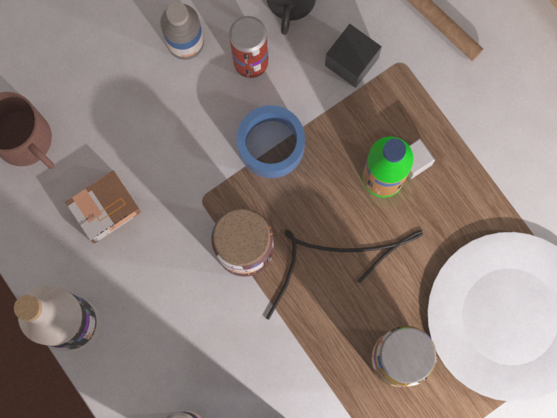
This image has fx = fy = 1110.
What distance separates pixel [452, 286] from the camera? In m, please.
approx. 1.6 m
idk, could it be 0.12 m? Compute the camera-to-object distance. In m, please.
approx. 1.6 m
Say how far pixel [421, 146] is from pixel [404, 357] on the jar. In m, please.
approx. 0.33 m
